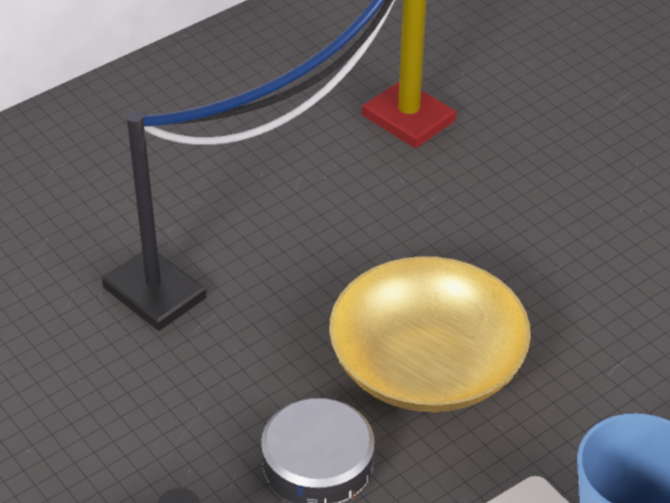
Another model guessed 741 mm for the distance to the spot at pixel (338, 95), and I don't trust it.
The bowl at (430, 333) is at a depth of 1324 mm.
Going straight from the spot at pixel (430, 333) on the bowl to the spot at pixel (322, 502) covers 196 mm.
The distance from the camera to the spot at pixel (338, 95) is 1544 mm.
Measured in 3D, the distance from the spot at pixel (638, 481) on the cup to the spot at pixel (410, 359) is 215 mm.
